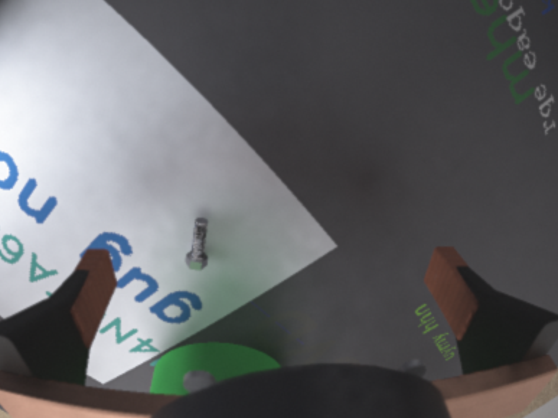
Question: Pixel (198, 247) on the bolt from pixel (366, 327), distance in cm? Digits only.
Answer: 9.9

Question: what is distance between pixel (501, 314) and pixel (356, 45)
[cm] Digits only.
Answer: 8.9

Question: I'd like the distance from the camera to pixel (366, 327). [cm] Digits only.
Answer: 16.8

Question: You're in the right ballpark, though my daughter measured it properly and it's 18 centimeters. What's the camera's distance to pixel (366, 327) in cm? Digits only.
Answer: 18

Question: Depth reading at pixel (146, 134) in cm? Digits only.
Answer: 11.7

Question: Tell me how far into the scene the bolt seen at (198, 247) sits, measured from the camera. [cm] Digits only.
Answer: 13.6

